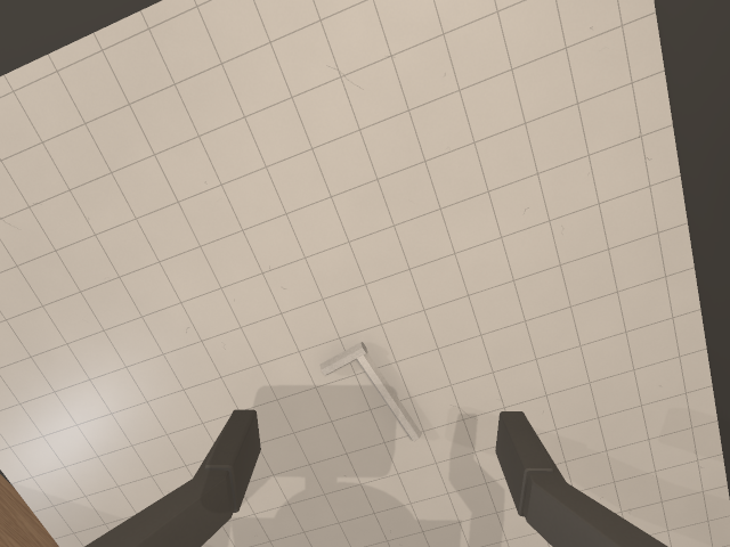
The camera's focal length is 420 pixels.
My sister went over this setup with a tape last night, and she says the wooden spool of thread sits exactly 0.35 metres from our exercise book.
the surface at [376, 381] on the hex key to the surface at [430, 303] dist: 0.043 metres
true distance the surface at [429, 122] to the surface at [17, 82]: 0.159 metres
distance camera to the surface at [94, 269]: 0.181 metres
